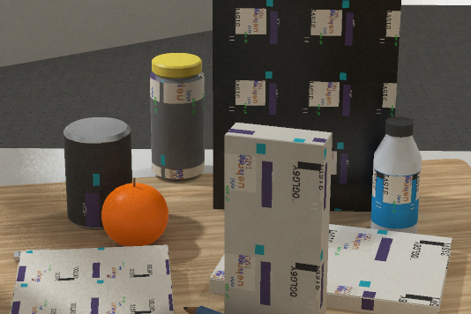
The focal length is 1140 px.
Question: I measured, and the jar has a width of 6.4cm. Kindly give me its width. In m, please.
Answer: 0.064 m

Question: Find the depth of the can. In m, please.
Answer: 1.239 m

